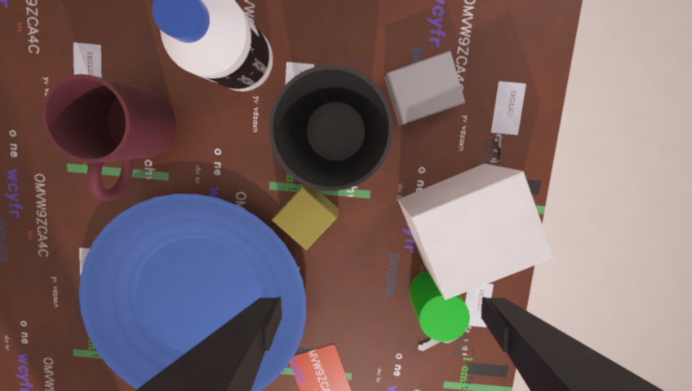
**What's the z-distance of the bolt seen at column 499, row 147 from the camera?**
35.5 centimeters

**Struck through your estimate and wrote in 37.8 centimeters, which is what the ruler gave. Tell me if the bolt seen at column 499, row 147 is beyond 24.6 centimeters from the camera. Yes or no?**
Yes

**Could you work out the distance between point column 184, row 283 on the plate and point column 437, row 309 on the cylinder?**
27.5 centimeters

